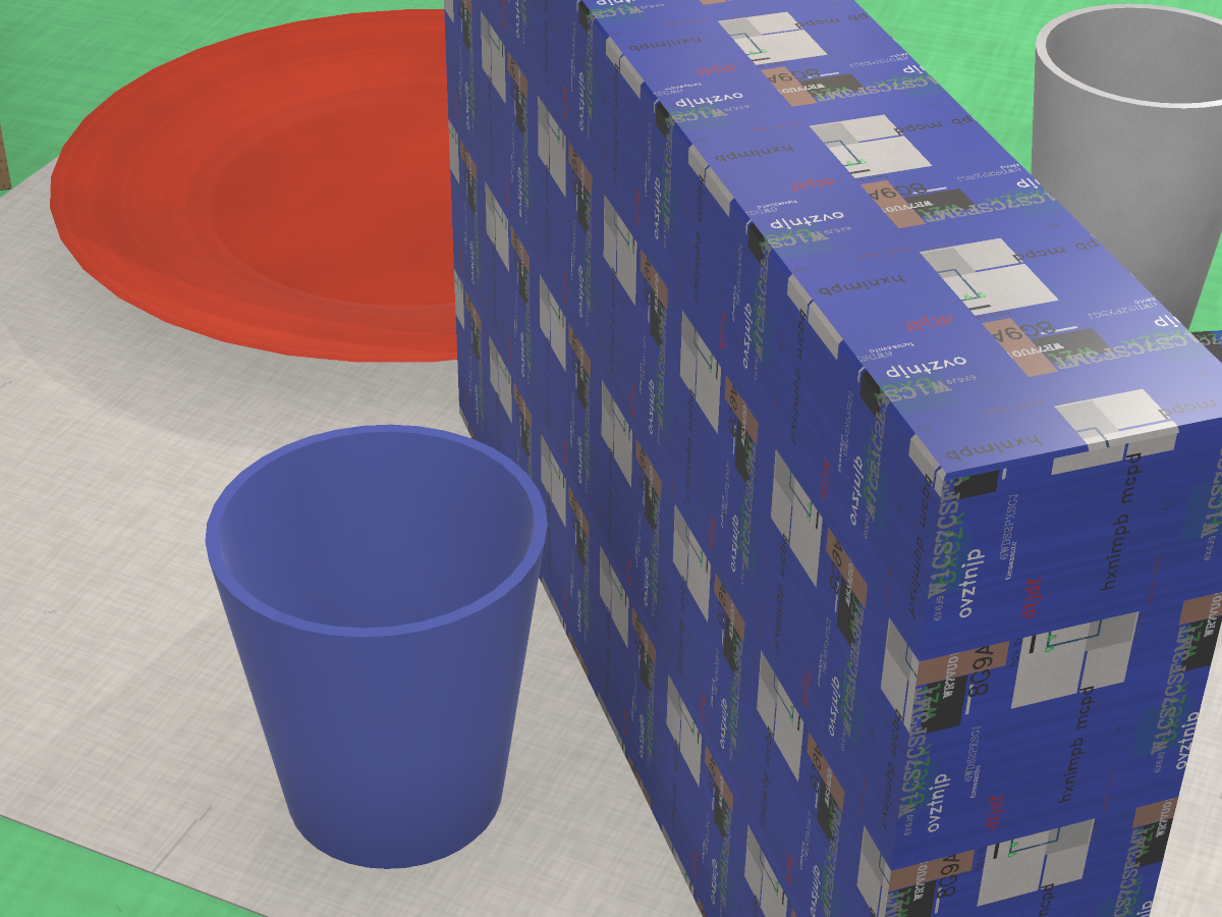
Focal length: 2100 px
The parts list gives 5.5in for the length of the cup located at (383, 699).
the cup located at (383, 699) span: 5.5in
